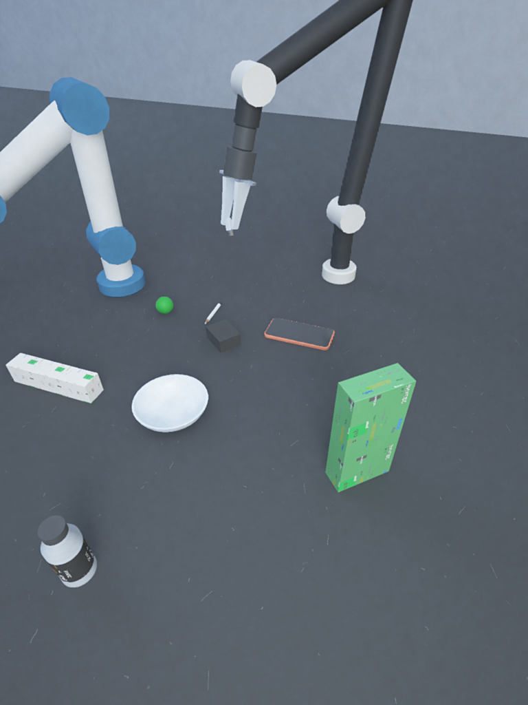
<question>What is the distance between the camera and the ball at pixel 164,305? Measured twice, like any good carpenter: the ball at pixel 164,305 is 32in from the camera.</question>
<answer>32in.</answer>
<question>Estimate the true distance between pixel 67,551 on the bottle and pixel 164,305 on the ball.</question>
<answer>19in.</answer>
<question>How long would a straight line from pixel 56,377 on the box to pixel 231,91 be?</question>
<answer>87in.</answer>
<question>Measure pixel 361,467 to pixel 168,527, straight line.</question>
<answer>9in.</answer>
